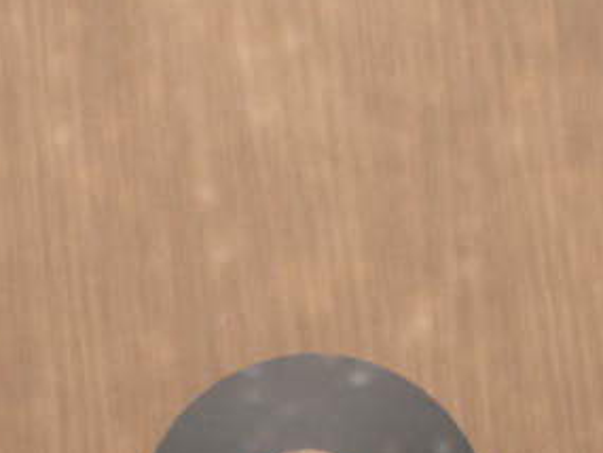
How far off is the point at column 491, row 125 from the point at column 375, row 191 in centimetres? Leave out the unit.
4.3
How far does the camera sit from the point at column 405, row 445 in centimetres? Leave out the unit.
76.1
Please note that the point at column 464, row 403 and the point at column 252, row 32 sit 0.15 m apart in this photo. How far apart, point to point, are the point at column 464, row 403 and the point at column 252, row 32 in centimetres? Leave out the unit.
15
